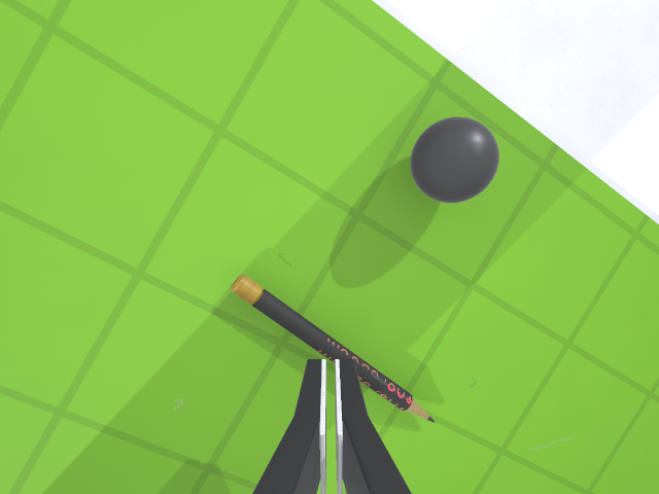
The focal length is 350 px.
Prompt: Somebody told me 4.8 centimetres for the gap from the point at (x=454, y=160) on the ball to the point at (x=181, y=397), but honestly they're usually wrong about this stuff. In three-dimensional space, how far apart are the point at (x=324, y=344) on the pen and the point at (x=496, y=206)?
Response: My estimate is 9 centimetres.

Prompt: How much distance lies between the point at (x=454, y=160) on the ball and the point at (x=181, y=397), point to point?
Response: It's about 12.9 centimetres.

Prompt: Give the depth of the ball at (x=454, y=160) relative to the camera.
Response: Somewhere near 10.9 centimetres.

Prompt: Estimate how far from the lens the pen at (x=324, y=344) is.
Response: 13.2 centimetres from the camera.

